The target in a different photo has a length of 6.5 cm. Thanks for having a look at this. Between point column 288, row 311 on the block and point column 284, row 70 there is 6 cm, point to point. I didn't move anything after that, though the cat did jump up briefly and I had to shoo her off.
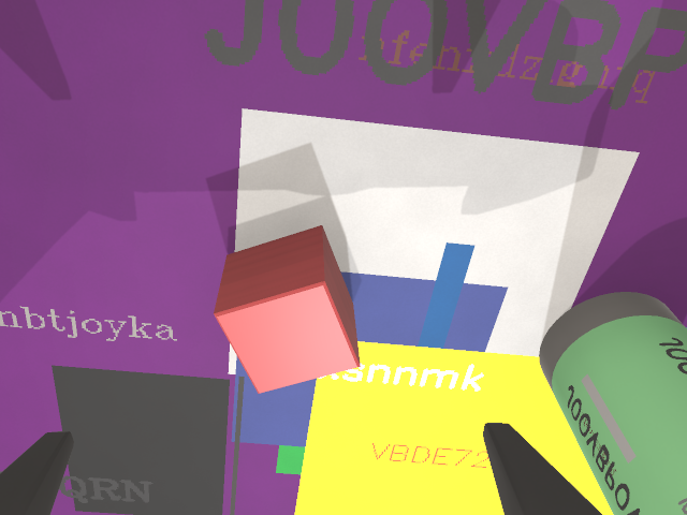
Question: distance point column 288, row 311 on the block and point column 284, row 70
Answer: 6 cm

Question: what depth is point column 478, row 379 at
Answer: Around 20.1 cm

